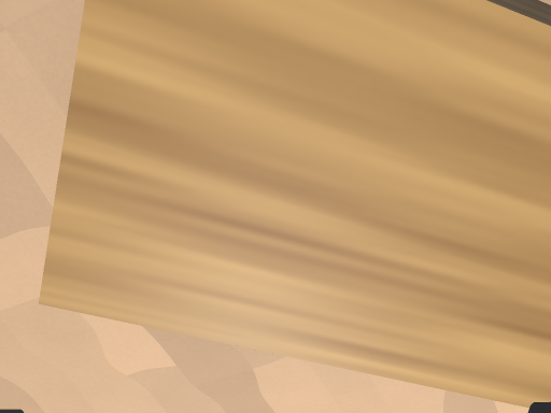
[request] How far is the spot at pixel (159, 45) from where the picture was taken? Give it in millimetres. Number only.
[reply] 55
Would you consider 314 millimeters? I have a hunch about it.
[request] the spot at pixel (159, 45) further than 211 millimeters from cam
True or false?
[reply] false
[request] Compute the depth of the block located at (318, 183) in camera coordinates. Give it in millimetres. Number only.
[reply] 65
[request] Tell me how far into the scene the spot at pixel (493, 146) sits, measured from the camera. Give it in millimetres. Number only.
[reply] 63
